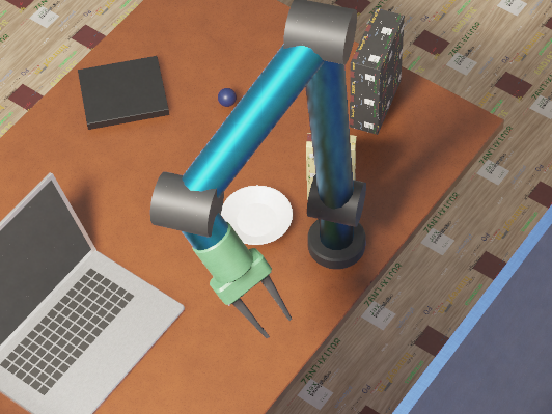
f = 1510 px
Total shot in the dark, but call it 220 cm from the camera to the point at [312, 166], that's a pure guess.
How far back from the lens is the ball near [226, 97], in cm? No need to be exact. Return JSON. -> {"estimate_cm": 315}
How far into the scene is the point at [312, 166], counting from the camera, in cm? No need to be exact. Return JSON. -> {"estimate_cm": 293}
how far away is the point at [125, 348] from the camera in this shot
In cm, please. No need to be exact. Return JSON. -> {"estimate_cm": 284}
